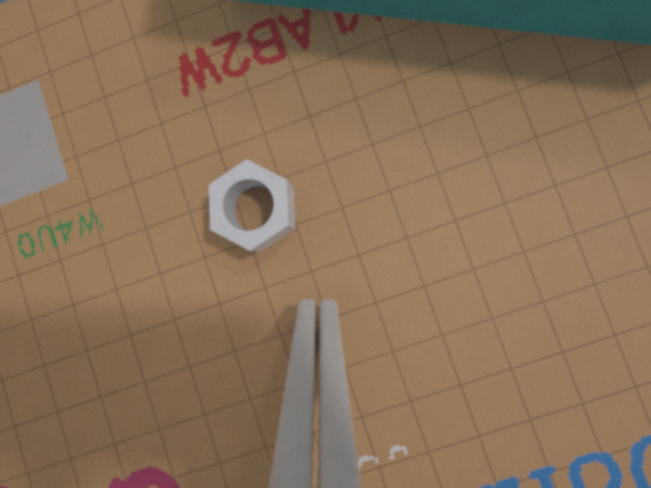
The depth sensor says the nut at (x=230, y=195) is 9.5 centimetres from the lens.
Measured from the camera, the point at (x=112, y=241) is 10.2 centimetres away.
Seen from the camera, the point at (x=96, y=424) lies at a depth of 10 centimetres.
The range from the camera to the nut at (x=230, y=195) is 9.5 centimetres.
